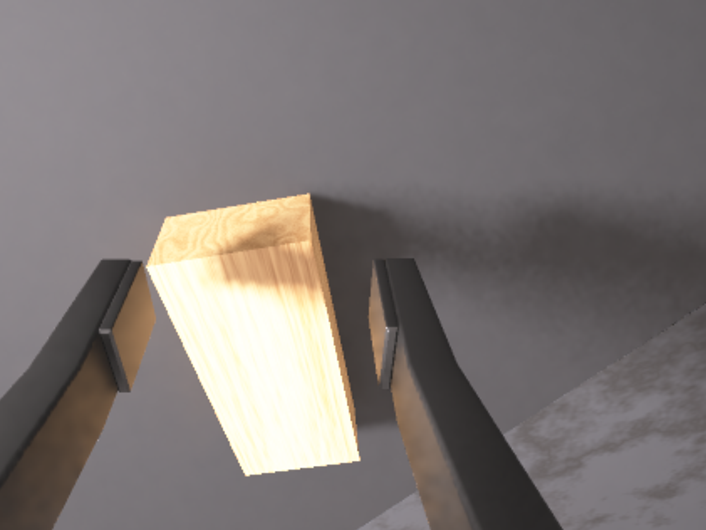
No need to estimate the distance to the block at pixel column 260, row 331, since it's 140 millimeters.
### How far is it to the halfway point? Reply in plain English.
It works out to 70 millimeters.

